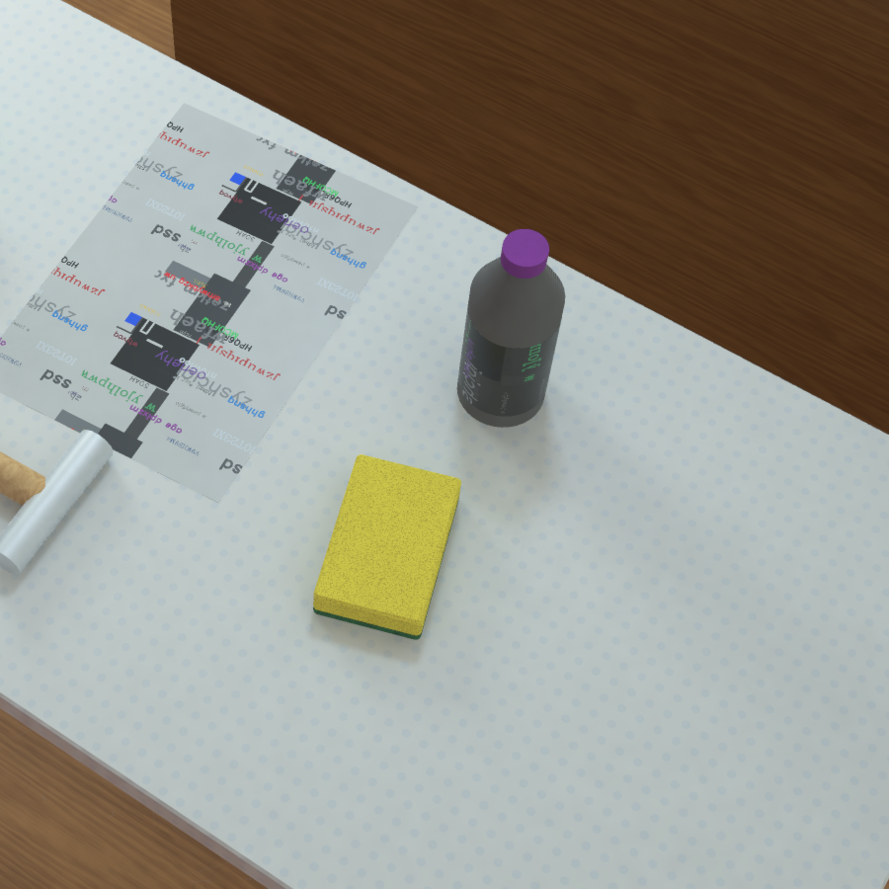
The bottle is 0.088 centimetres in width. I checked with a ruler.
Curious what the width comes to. Roughly 6 centimetres. The 0.088 centimetres figure must have the wrong number or unit.
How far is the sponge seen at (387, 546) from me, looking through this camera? ~123 centimetres
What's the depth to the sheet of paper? ~137 centimetres
